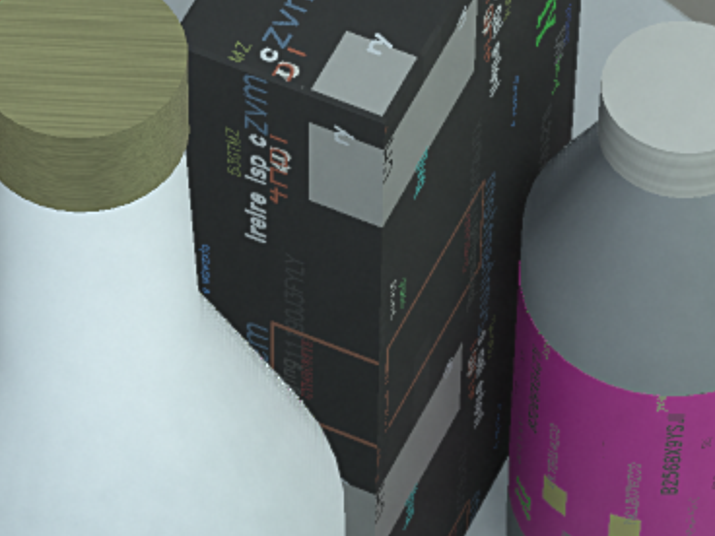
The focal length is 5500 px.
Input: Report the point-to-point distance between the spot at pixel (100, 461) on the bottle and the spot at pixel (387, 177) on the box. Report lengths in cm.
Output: 12.7 cm
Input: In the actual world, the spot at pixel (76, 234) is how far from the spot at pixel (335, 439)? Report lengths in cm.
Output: 21.9 cm
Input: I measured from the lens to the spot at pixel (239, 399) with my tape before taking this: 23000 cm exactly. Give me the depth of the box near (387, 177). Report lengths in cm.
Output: 92.8 cm
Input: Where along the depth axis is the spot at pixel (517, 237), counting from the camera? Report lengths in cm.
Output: 103.4 cm
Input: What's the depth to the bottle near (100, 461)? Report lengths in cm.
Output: 81.7 cm
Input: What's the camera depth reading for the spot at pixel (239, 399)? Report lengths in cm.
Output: About 83.1 cm, going by the photo. Is 23000 cm a typo?
